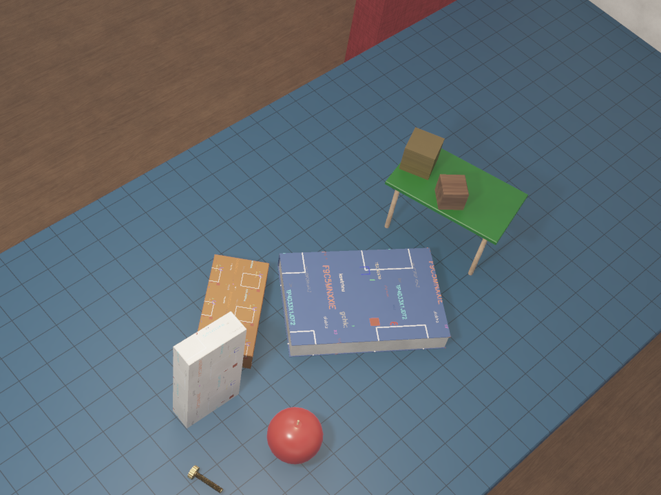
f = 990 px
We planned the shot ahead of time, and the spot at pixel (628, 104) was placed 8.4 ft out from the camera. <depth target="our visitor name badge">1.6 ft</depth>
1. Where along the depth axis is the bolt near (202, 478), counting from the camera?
5.9 ft
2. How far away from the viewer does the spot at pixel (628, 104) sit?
8.4 ft
